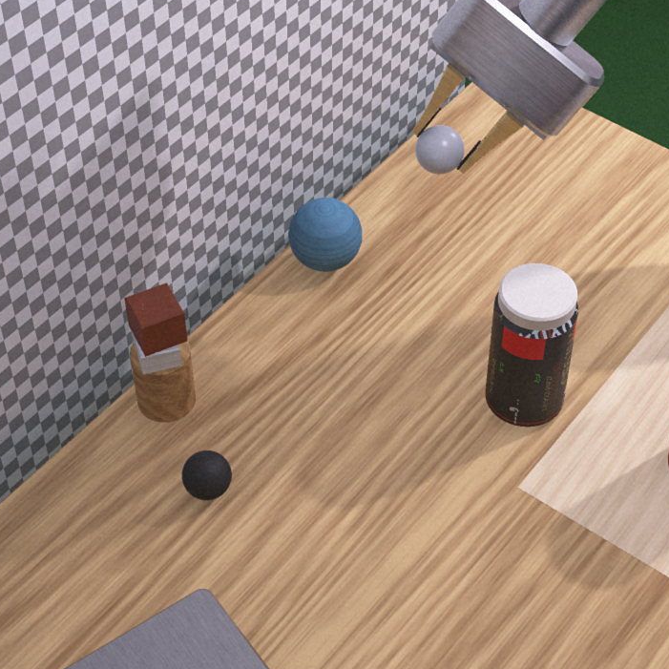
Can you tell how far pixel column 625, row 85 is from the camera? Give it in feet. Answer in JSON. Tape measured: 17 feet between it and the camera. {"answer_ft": 17}
